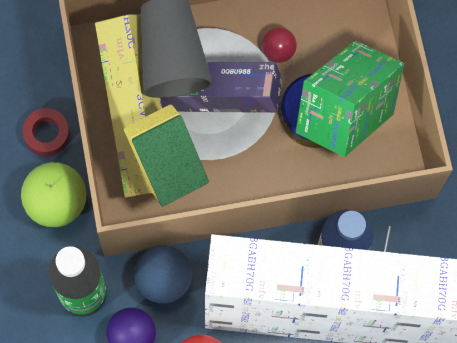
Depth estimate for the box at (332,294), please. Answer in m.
About 1.49 m
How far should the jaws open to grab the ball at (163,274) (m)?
About 0.07 m
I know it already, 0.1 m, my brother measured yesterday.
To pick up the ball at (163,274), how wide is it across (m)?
0.1 m
